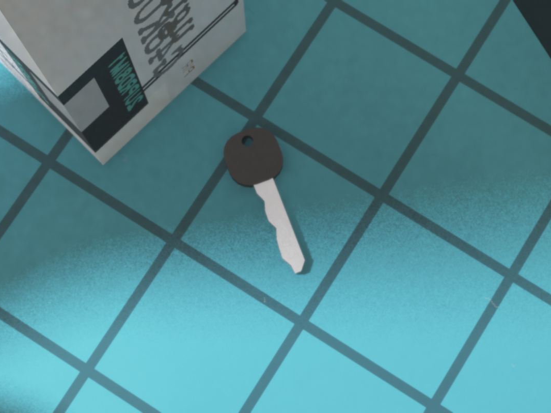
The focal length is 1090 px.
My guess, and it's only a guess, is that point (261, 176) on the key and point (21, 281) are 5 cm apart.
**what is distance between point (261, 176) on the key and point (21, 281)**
roughly 9 cm

